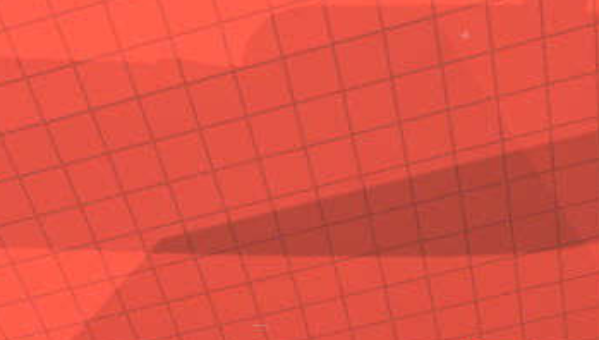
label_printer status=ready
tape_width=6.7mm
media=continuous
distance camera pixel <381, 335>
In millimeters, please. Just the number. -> 239
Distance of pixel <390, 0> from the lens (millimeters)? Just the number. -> 187
